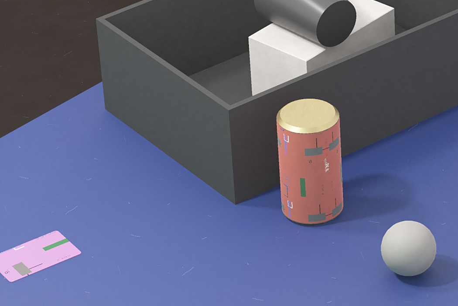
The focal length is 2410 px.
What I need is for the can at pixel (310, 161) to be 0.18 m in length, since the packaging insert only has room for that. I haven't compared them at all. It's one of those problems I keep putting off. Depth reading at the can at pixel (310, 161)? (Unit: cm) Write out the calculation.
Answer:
Actual size ≈ 13.4 cm
Edge pixels: (307, 98), (312, 225)
Size in pixels = sqrt((312 - 307)^2 + (225 - 98)^2) = 127 px
Distance = focal length * actual size / size in pixels = 2410 * 13.4 / 127 = 254.3 cm
